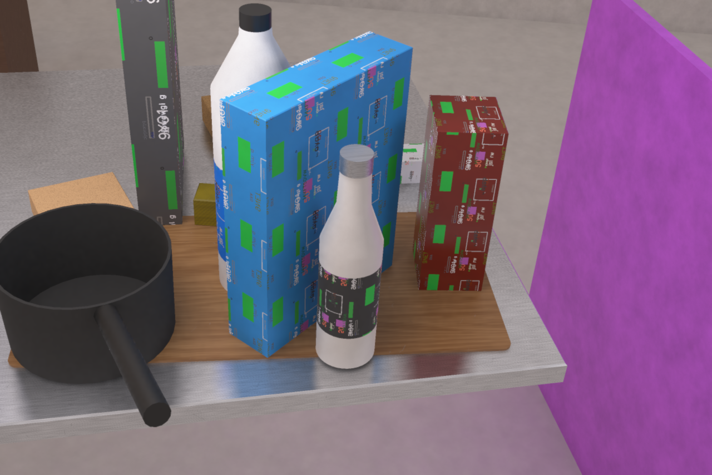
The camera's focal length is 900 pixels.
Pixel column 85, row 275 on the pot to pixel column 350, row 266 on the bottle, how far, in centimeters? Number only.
33.3
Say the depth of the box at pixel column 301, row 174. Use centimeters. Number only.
81.4
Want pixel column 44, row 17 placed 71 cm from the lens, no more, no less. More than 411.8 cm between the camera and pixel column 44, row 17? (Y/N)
N.
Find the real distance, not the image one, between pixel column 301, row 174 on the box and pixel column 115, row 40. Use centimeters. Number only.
253.1
